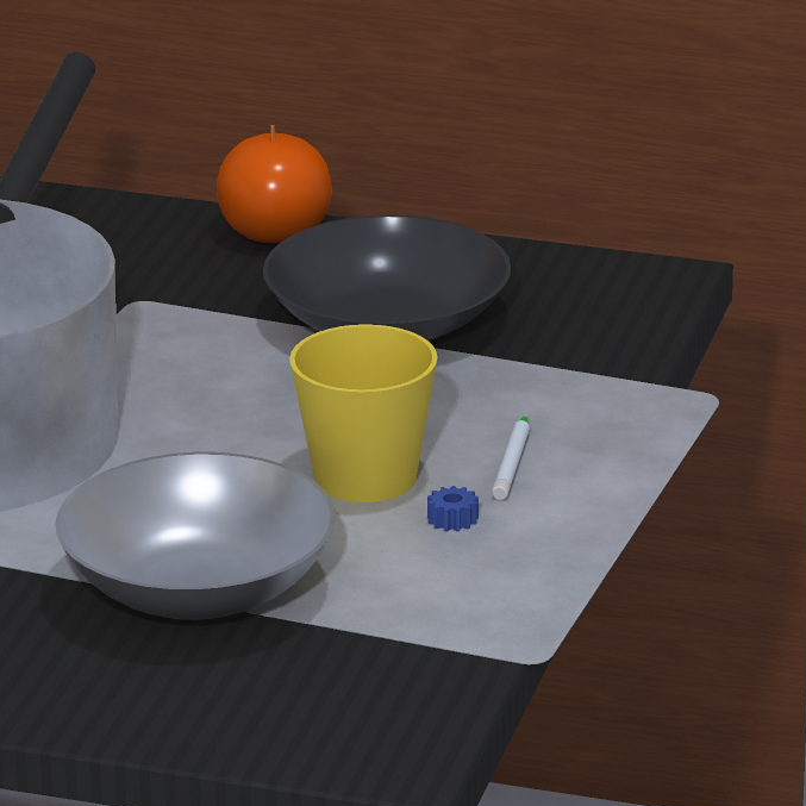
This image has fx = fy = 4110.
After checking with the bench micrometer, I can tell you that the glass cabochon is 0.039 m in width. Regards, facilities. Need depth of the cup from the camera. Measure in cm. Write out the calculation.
Real size: about 7.3 cm
Edge pixels: (301, 413), (426, 413)
Size in pixels = 426 - 301 = 125 px
Depth = focal length * real size / size in pixels = 4110 * 7.3 / 125 = 240.0 cm
